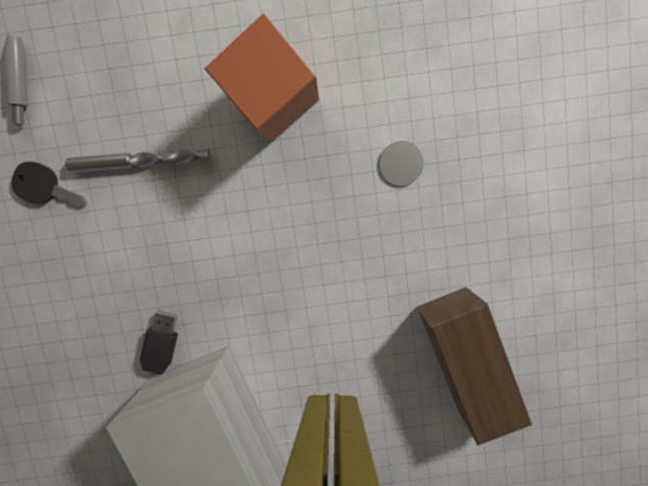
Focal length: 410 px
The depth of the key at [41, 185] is 237 mm.
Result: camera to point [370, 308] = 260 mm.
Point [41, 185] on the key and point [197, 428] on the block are 170 mm apart.
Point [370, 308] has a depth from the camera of 260 mm.
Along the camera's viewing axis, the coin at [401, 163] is 244 mm out.
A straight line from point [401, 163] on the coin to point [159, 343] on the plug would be 186 mm long.
